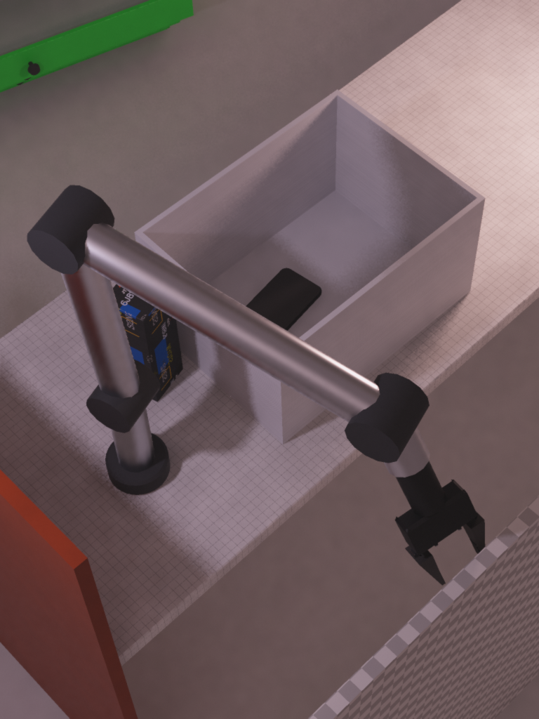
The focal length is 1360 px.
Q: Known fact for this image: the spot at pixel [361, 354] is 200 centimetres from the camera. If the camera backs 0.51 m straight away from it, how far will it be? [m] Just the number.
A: 2.51
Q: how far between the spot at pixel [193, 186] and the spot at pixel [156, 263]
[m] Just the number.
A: 1.65
